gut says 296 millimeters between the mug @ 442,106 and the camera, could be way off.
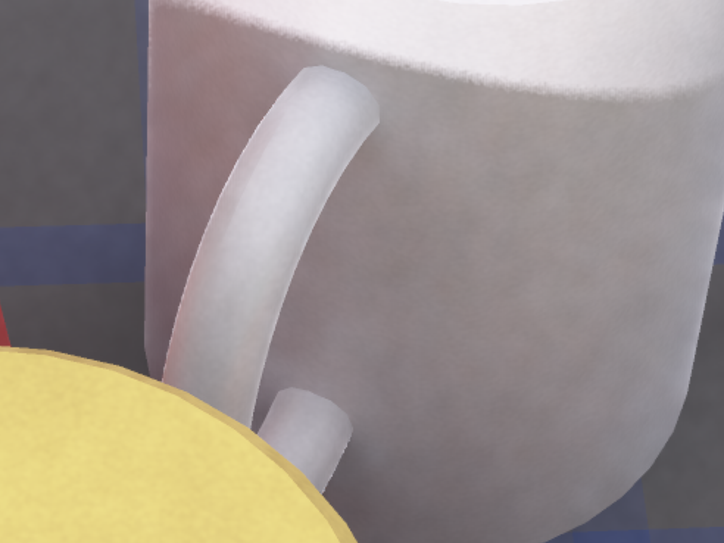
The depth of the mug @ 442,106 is 409 millimeters.
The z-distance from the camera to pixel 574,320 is 443 millimeters.
